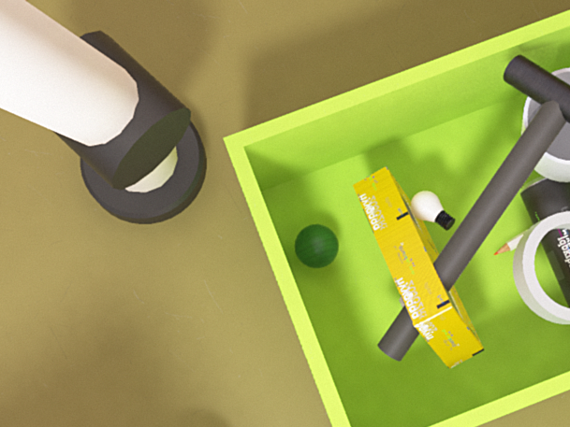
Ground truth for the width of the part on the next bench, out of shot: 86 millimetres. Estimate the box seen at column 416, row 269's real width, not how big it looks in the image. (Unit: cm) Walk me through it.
Distance from the camera ≈ 99.4 cm
Edges: (393, 278), (435, 258)
Apparent span = sqrt((435 - 393)^2 + (278 - 258)^2) = 47 px
Focal length ≈ 1160 px
Real span = distance from the camera * apparent span / focal length = 99.4 * 47 / 1160 = 4.0 cm
